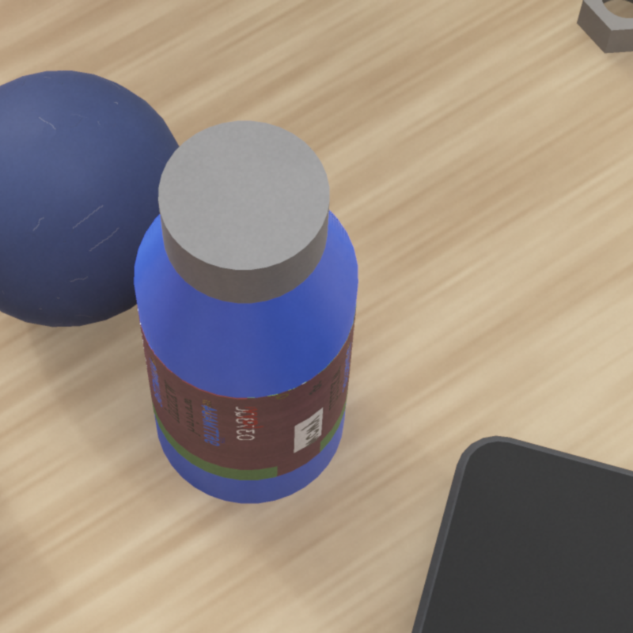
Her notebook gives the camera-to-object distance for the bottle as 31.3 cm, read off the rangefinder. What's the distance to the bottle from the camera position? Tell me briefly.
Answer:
The depth is 31.3 cm.
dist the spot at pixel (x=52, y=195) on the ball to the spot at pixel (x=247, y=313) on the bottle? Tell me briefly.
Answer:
It comes to 6.6 cm.
